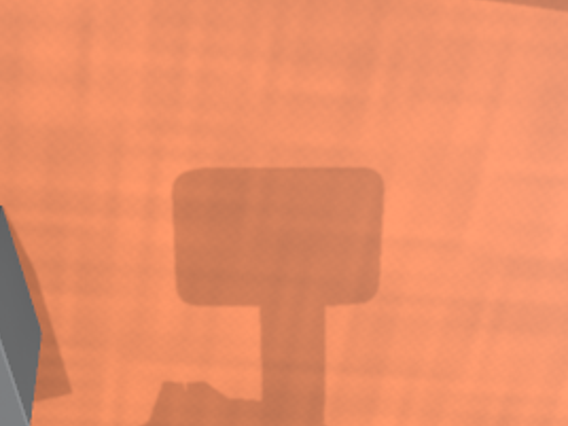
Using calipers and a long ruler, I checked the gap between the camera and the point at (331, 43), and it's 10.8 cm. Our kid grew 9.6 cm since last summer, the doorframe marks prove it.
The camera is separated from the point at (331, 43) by 10.8 cm.
